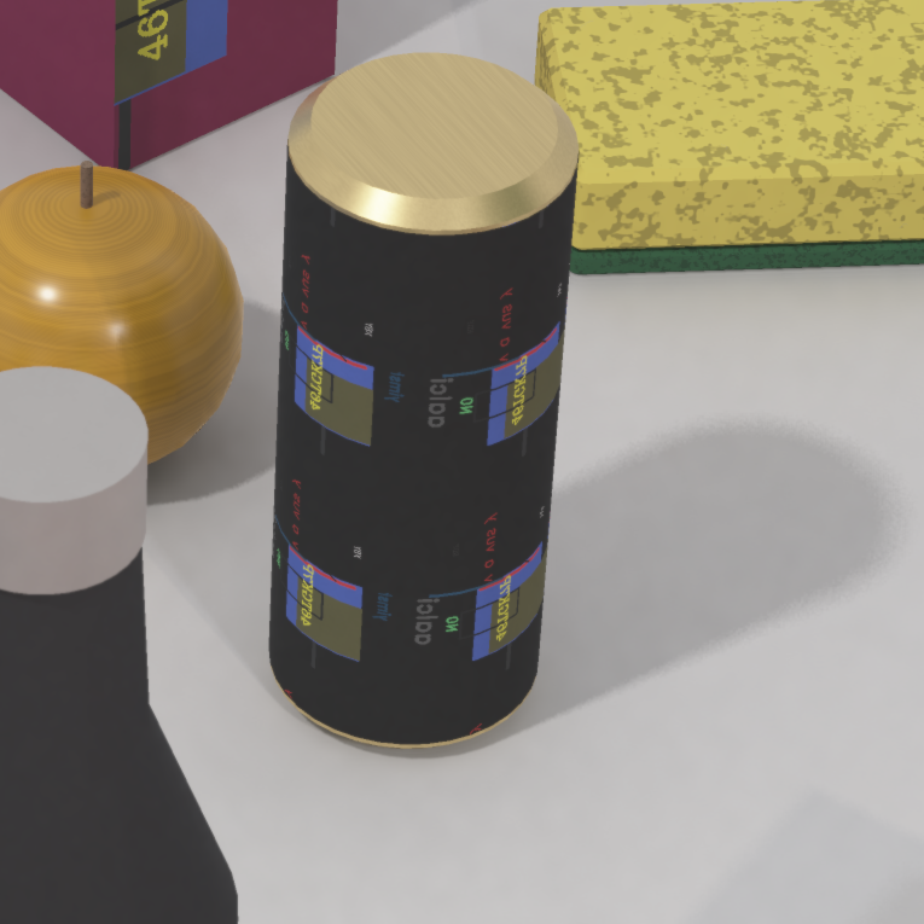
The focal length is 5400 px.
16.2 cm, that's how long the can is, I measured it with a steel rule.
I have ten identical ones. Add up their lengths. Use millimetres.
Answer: 1620 mm
